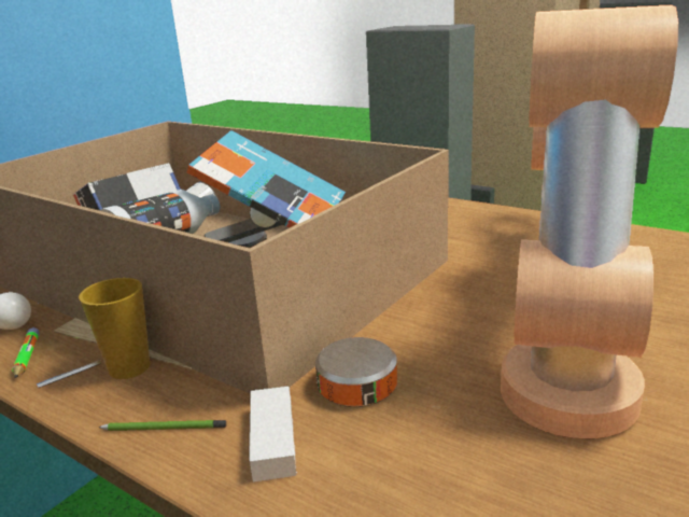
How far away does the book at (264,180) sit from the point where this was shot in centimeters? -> About 85.2 centimetres from the camera.
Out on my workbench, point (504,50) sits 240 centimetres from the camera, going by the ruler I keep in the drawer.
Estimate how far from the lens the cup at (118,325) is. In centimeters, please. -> 69.1 centimetres from the camera.
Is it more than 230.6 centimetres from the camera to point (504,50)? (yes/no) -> Yes.
